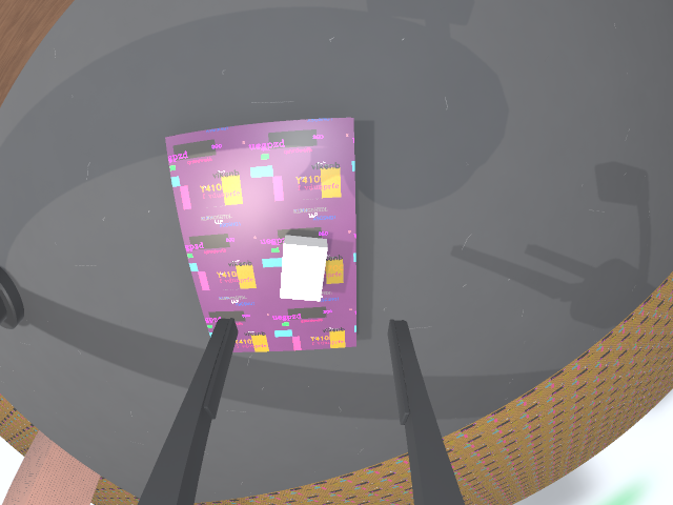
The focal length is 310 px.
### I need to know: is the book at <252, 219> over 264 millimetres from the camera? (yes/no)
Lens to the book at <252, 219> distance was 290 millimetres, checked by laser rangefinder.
yes

